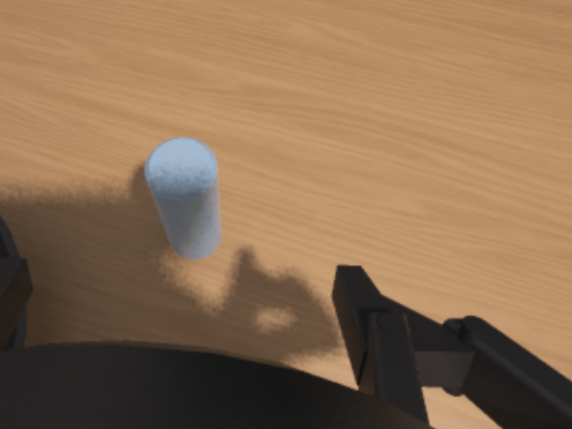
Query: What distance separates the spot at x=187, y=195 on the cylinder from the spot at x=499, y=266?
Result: 0.128 m
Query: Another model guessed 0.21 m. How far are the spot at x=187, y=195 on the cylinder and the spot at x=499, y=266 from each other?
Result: 0.128 m
